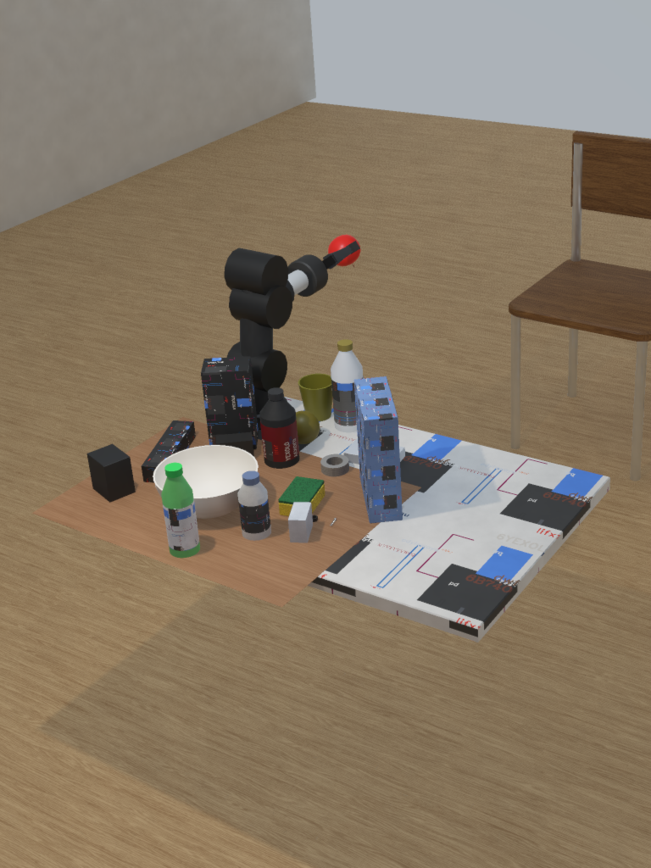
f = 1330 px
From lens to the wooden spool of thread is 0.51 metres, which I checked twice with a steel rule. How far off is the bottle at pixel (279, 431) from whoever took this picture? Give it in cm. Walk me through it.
Actual span ≈ 6.8 cm
Opposite edges: (261, 429), (296, 426)
Span in the image = sqrt((296 - 261)^2 + (429 - 426)^2) = 35 px
Distance from the camera = focal length * actual span / span in the image = 1330 * 6.8 / 35 = 258.4 cm
